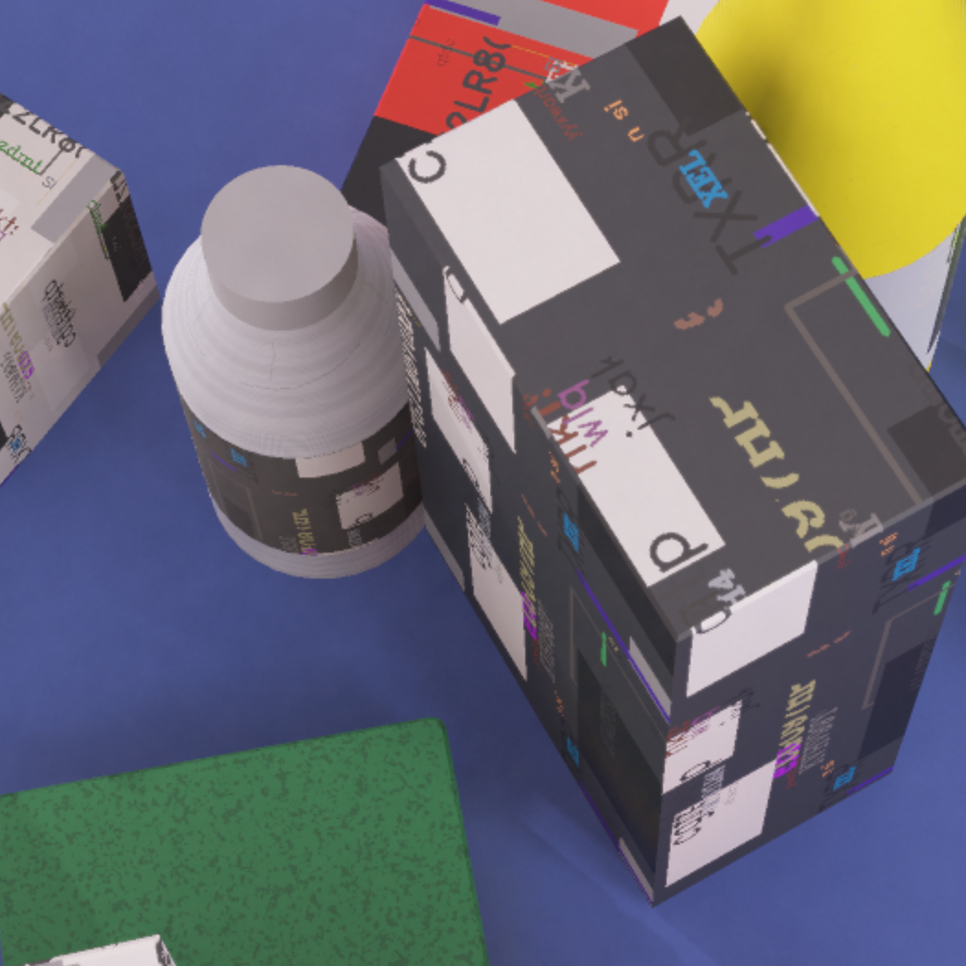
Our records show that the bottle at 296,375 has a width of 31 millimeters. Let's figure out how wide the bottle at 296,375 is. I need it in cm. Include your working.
True span = 3.1 cm (given)
No estimate is needed, so the answer is 3.1 cm.
